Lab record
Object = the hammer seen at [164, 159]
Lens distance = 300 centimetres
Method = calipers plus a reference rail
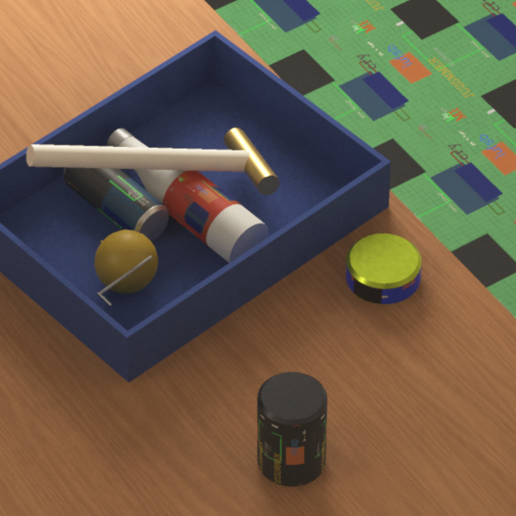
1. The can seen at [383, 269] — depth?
296 centimetres.
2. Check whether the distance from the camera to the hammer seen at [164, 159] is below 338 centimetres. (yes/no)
Yes.
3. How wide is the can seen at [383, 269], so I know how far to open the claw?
7 centimetres.
